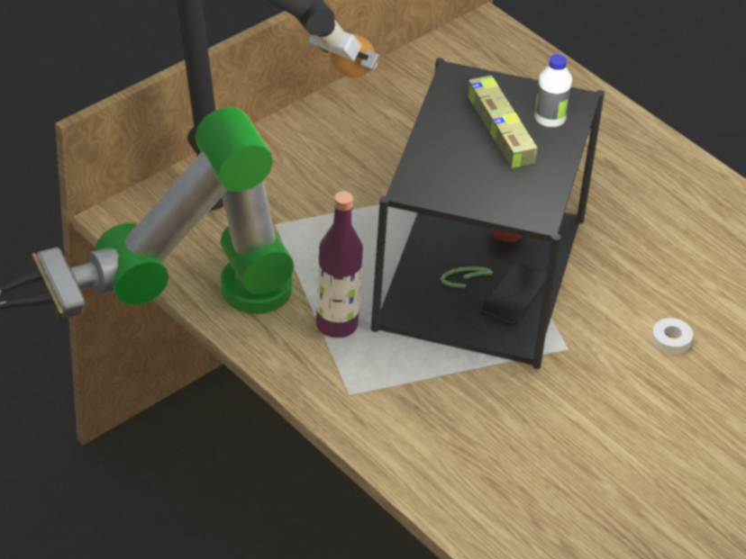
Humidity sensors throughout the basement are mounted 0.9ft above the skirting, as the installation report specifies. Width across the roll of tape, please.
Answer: 0.2ft
